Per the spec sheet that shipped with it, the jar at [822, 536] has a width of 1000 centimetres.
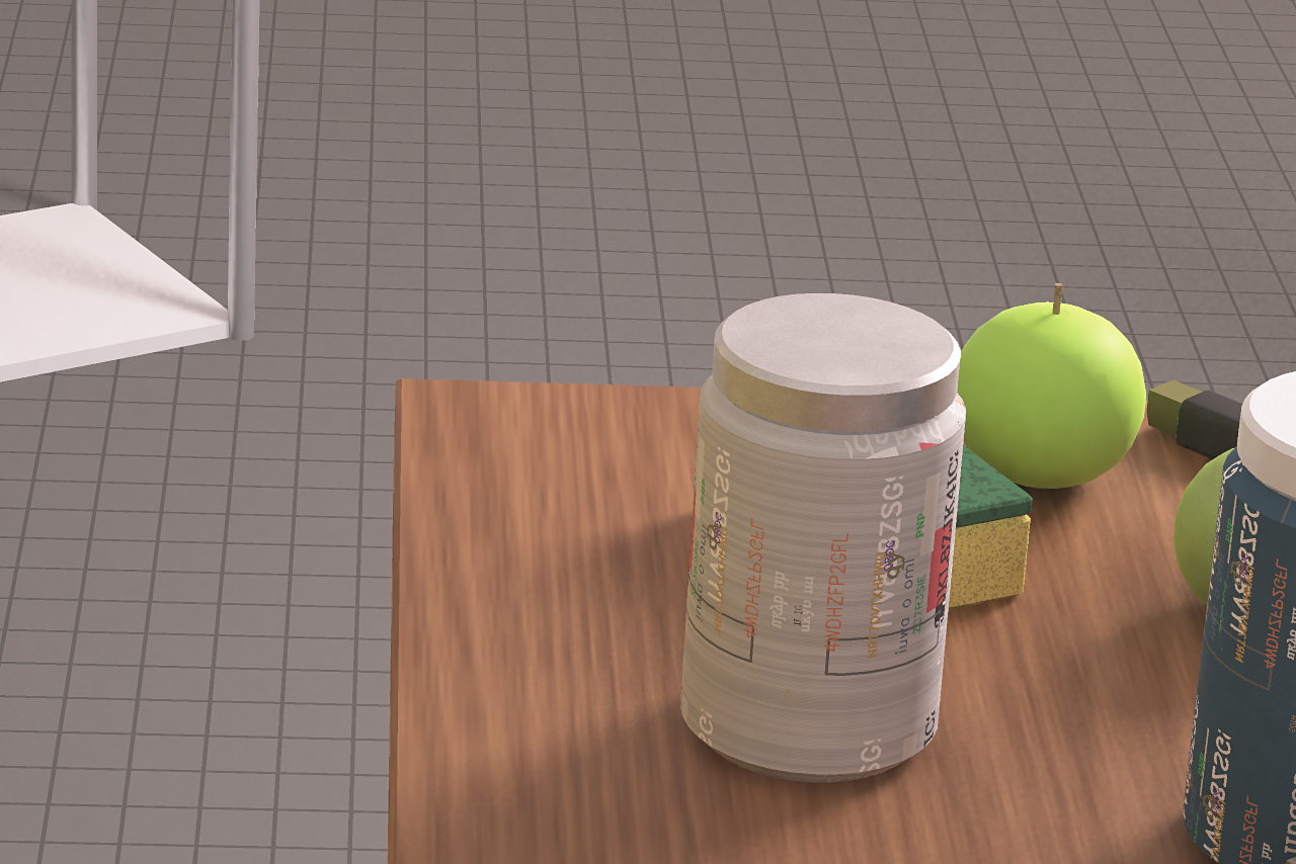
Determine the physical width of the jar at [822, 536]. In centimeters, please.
That 1000 centimetres doesn't fit this picture. I'd estimate 7 centimetres.
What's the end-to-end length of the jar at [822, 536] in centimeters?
Approx. 14 centimetres
